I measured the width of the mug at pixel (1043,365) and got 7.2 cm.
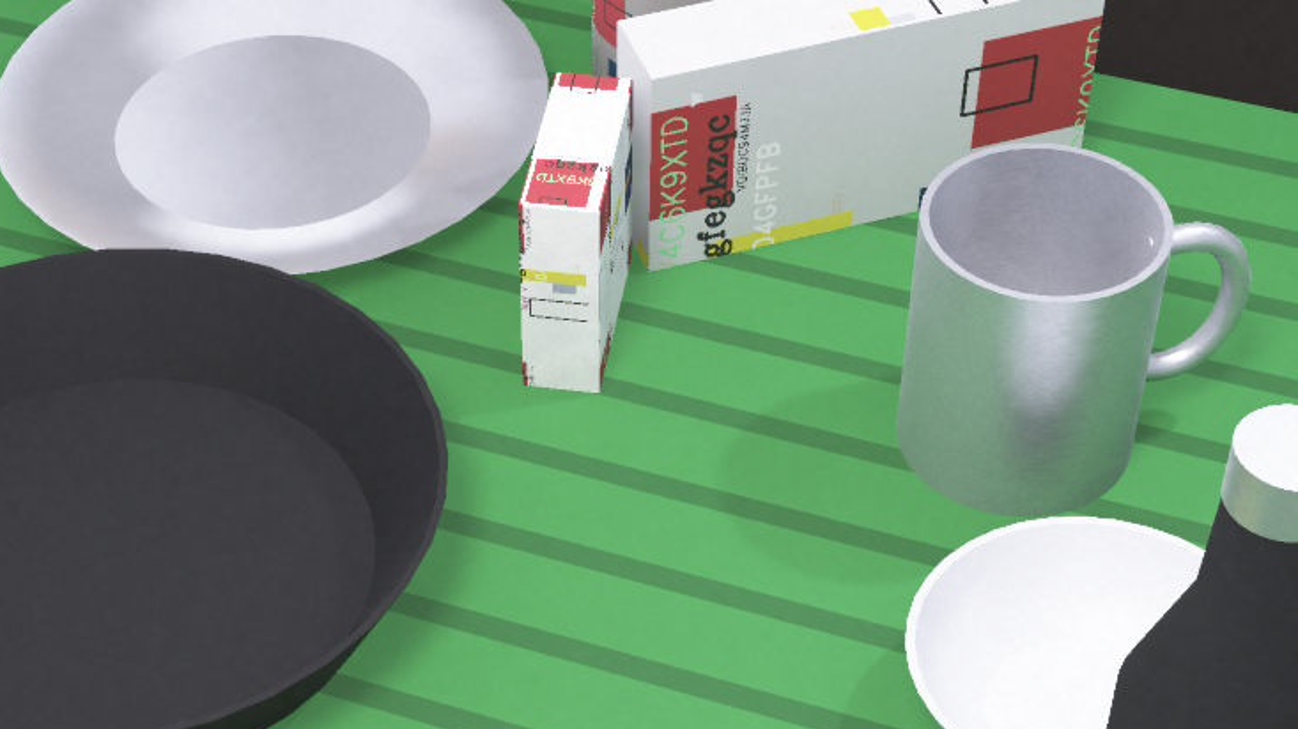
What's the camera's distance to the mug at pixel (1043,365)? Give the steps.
True span = 7.2 cm, as given
Endpoints: (916, 254), (1141, 399)
Span in the image = sqrt((1141 - 916)**2 + (399 - 254)**2) = 268 px
Focal length ~ 2730 px
Depth = focal length * true span / span in the image = 2730 * 7.2 / 268 = 73.3 cm
